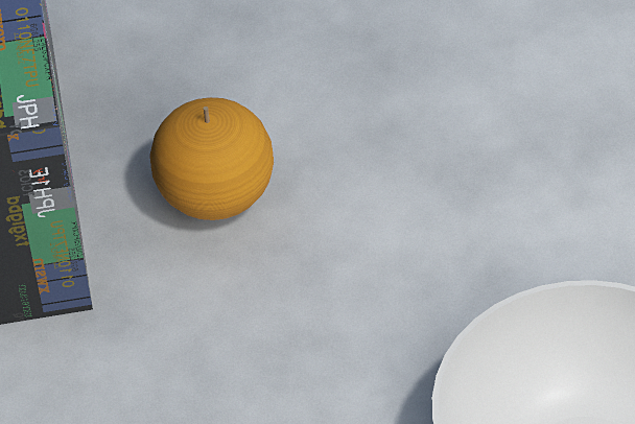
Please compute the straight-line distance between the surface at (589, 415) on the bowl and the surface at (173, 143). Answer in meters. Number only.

0.26

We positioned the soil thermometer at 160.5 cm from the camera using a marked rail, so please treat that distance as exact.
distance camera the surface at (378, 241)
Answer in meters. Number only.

1.56

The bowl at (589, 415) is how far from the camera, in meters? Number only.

1.48

